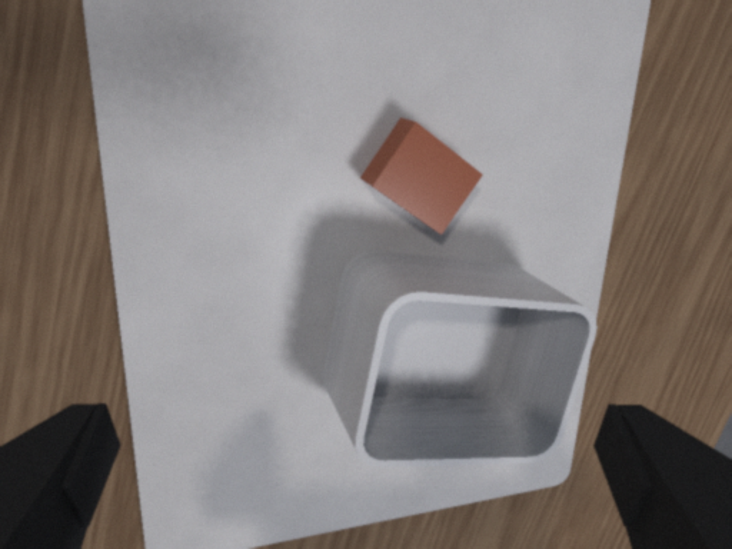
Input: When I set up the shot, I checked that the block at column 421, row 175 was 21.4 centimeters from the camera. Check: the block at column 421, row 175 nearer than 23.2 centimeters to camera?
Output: yep
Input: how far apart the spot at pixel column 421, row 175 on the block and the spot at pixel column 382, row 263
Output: approx. 3.4 centimeters
